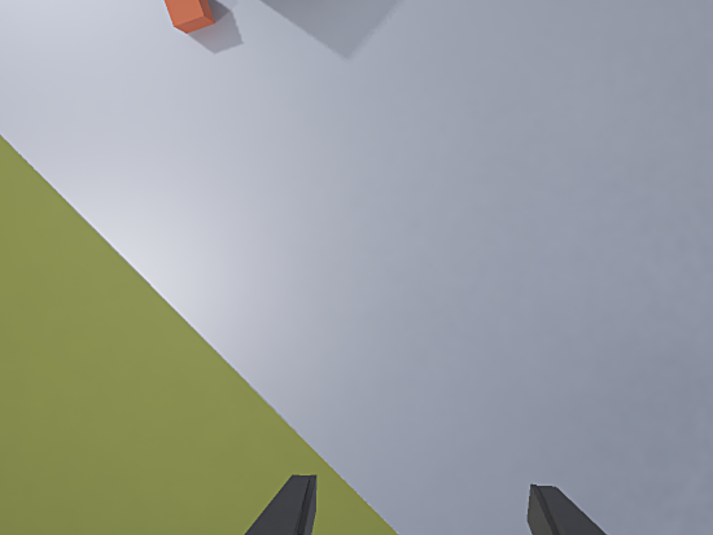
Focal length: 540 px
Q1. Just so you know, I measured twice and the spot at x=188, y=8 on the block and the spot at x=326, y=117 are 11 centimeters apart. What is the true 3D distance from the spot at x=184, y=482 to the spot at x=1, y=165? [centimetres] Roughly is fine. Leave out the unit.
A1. 73

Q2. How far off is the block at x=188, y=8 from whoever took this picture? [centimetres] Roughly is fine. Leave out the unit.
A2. 35

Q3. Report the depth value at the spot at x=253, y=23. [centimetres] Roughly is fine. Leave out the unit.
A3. 37

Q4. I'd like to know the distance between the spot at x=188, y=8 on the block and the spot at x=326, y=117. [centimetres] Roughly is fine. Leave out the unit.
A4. 11

